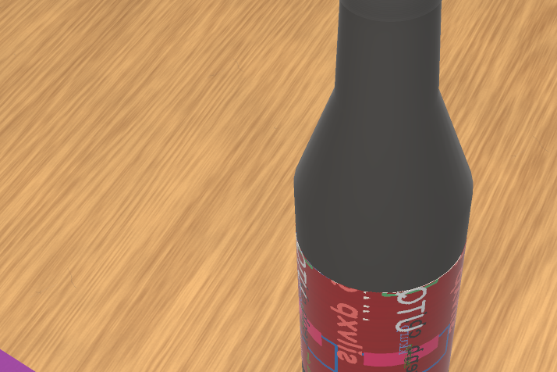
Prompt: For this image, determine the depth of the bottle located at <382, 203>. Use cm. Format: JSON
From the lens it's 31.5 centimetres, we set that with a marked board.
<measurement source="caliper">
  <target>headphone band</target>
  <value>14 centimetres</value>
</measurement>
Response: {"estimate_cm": 31.5}

